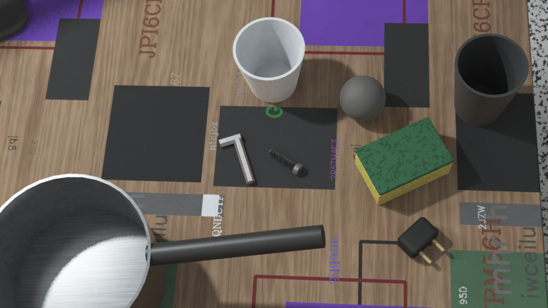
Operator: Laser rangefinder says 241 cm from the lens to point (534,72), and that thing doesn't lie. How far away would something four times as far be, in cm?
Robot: 964 cm
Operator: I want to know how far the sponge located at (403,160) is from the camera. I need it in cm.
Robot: 116 cm
